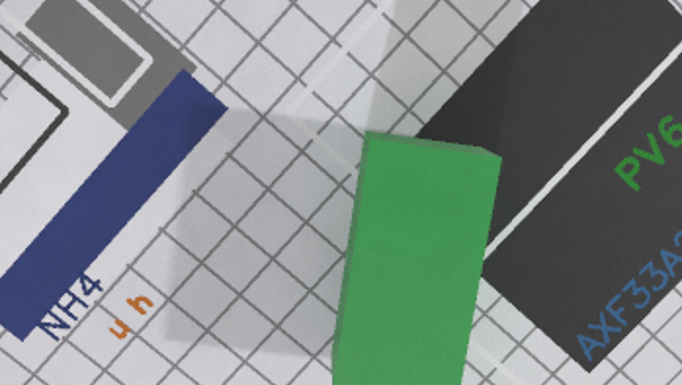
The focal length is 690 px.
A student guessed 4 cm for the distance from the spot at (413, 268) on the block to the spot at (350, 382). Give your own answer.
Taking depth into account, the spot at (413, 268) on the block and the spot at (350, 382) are 3 cm apart.
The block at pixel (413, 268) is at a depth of 16 cm.
